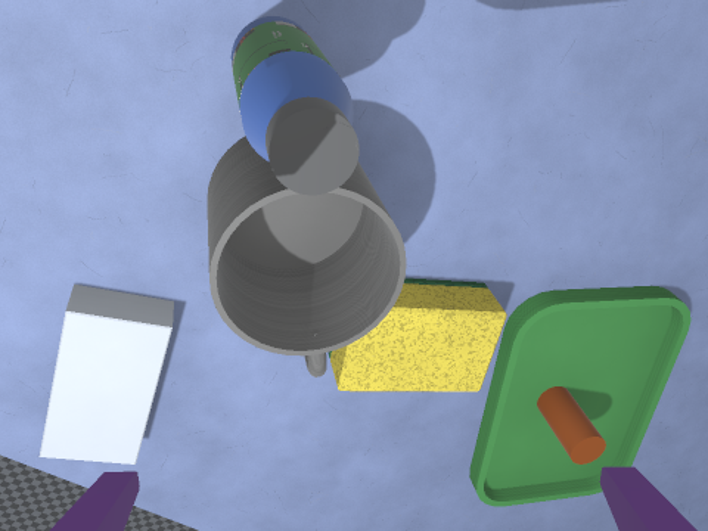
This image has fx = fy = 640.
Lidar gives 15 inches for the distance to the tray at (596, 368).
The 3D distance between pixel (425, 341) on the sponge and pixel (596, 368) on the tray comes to 5.4 inches.
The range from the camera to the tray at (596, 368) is 15 inches.
